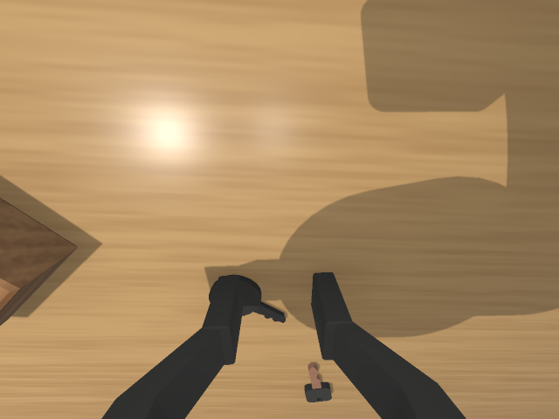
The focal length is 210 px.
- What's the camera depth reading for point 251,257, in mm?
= 94
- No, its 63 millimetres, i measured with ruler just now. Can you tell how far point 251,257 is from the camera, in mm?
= 63
